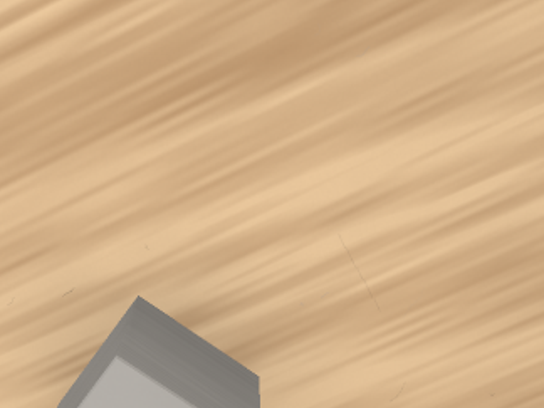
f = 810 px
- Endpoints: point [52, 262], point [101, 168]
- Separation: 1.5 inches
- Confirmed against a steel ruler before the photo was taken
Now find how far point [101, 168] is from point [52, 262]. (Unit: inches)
1.5 inches
